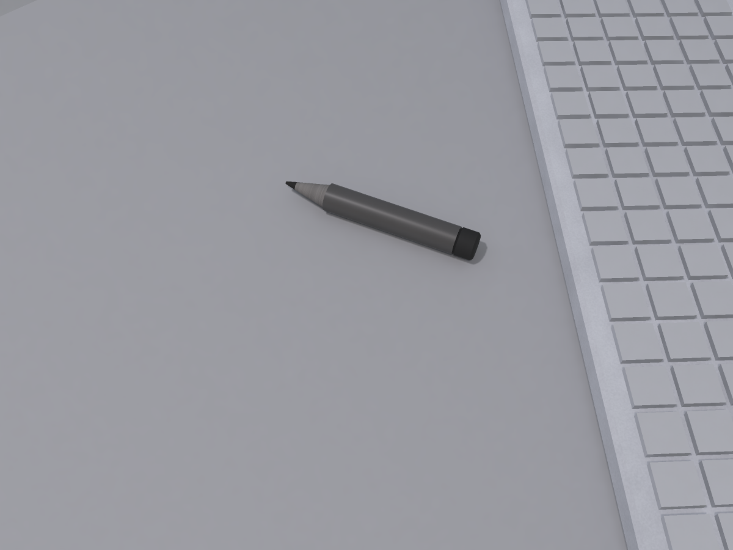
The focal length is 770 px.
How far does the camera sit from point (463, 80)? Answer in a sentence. The distance from the camera to point (463, 80) is 410 mm.
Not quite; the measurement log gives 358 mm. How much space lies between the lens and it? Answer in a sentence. Point (463, 80) sits 358 mm from the camera.
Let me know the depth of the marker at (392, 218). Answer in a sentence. Seen from the camera, the marker at (392, 218) lies at a depth of 298 mm.
